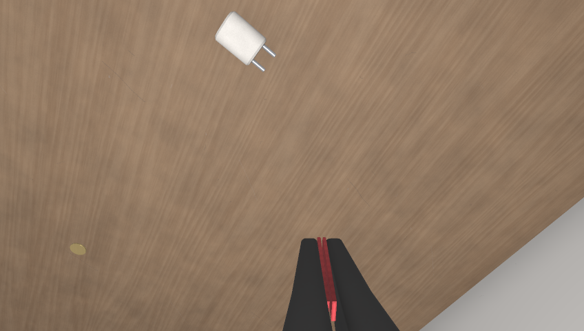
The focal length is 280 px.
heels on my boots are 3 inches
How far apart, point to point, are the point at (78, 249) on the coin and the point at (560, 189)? 28.3 inches
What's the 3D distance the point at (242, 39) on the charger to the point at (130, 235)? 13.6 inches
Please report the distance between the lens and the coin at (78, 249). 17.6 inches
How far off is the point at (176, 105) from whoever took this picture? 13.3 inches
